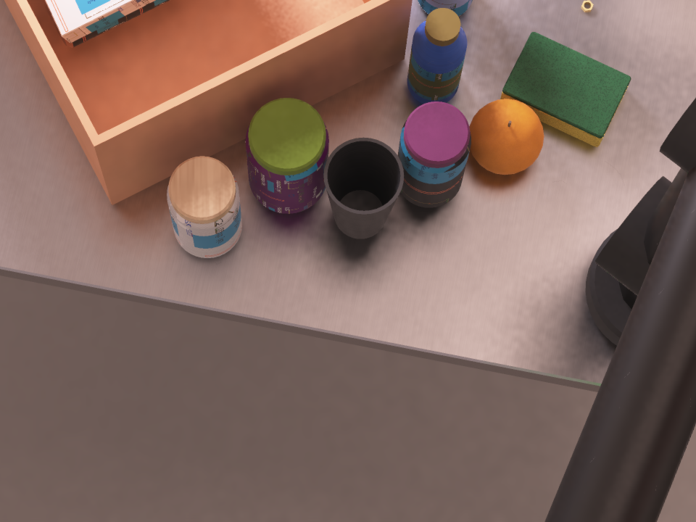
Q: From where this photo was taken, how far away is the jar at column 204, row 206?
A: 177 cm.
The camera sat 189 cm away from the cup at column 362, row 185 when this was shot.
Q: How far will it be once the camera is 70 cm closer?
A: 119 cm.
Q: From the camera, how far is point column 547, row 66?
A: 191 cm.
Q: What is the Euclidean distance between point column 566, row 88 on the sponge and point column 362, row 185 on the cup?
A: 20 cm.
